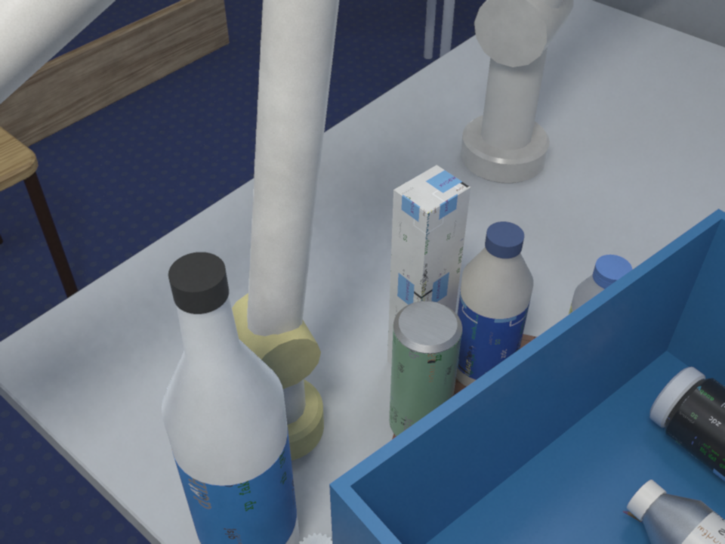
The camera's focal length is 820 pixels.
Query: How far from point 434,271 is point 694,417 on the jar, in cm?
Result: Looks like 24.1 centimeters.
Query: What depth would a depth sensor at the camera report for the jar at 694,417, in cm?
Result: About 65.9 centimeters.
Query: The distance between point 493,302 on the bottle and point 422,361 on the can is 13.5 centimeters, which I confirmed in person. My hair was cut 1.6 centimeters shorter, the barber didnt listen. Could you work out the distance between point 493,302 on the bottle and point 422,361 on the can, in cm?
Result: The stated value is 13.5 centimeters.
